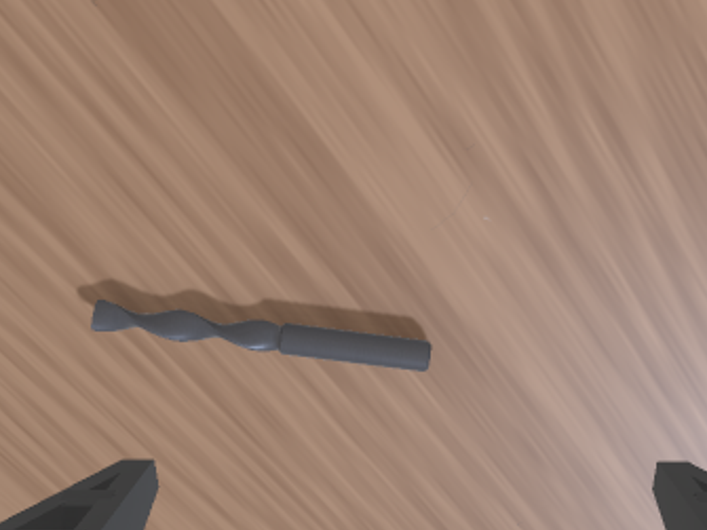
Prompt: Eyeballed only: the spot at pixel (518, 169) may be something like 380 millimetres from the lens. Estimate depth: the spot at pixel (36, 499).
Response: About 228 millimetres.

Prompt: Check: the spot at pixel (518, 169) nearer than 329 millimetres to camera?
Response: Yes

